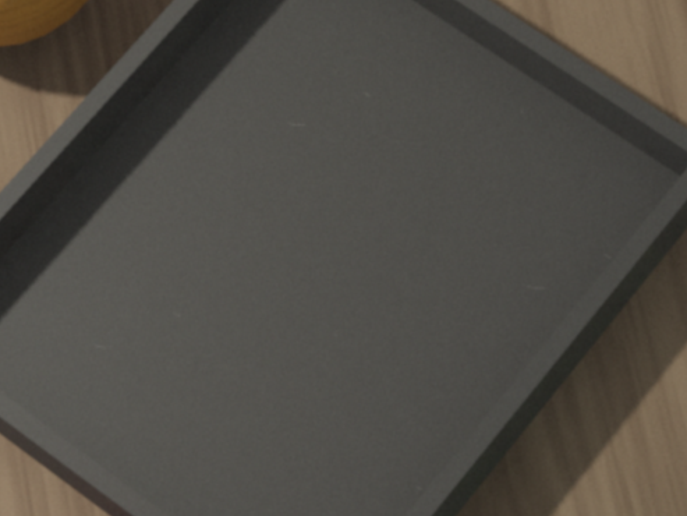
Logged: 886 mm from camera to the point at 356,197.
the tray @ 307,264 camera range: 878 mm
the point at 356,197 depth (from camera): 886 mm
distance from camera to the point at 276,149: 895 mm
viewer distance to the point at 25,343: 874 mm
